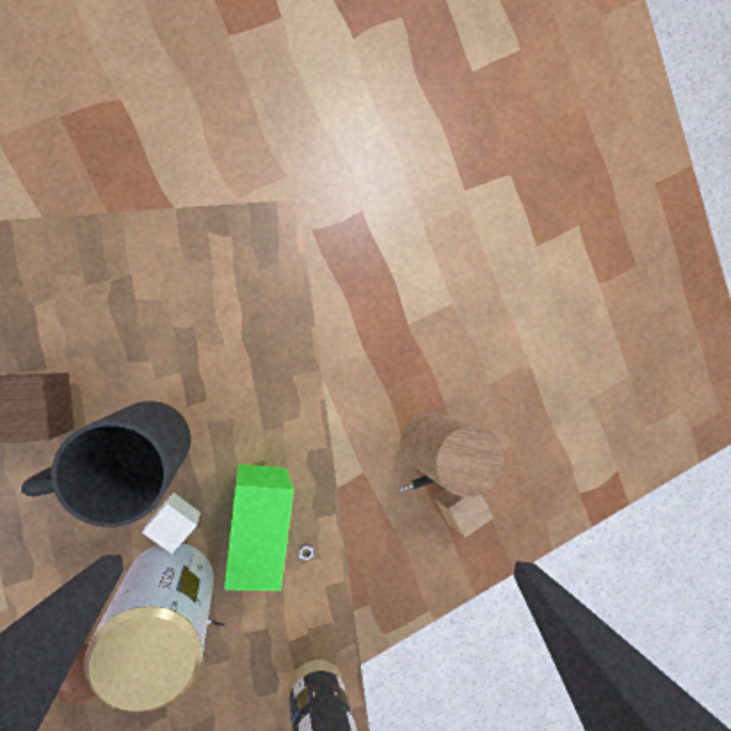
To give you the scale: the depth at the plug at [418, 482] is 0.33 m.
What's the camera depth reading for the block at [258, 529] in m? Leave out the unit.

0.256

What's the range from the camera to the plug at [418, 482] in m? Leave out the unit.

0.33

